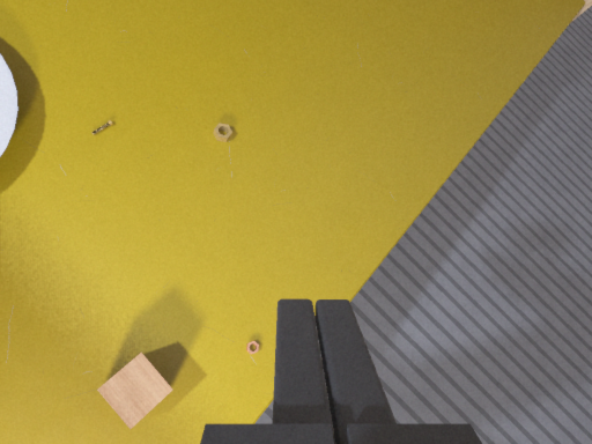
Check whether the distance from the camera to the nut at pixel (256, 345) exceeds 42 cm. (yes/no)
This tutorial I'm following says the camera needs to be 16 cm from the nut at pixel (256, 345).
no

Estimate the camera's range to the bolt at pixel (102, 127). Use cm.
Seen from the camera, the bolt at pixel (102, 127) lies at a depth of 37.2 cm.

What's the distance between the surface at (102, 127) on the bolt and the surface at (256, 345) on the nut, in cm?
From the surface at (102, 127) on the bolt to the surface at (256, 345) on the nut it is 24.4 cm.

